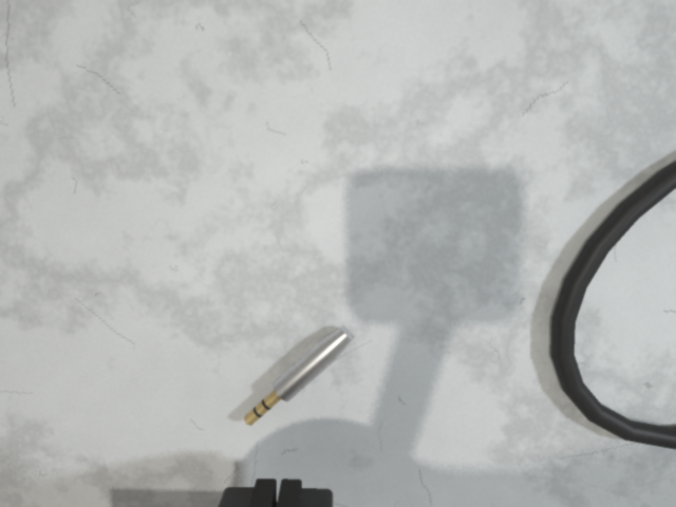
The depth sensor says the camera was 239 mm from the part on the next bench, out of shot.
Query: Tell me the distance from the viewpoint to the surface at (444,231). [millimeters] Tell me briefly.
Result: Somewhere near 129 mm.
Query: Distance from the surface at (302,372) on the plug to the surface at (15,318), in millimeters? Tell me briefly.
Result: roughly 85 mm
